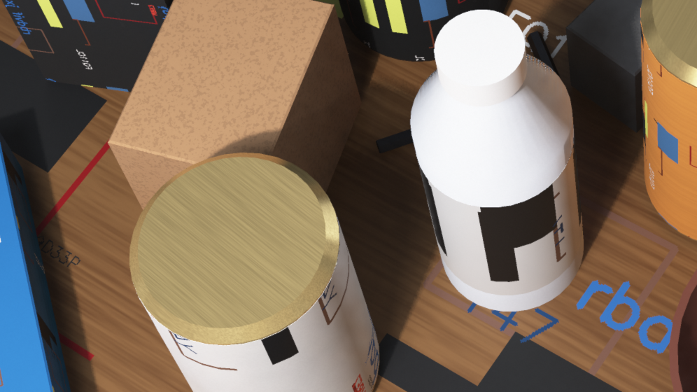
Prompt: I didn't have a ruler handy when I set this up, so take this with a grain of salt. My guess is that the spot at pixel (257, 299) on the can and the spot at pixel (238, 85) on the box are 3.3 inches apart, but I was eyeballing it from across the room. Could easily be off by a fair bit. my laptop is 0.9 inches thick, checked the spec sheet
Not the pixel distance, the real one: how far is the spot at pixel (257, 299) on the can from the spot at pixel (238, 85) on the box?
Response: Approx. 4.5 inches

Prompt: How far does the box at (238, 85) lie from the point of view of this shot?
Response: Approx. 28 inches

